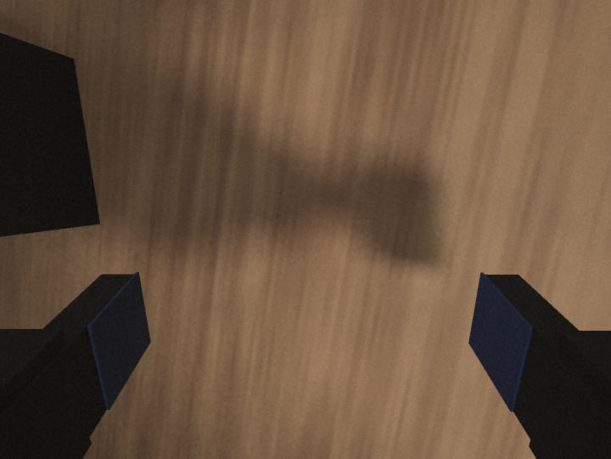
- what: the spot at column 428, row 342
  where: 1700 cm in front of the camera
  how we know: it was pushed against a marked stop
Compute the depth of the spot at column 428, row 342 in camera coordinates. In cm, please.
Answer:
It looks closer to 15.2 cm, so I'd double-check that 1700 cm.
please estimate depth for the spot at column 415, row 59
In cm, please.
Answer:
14.2 cm.
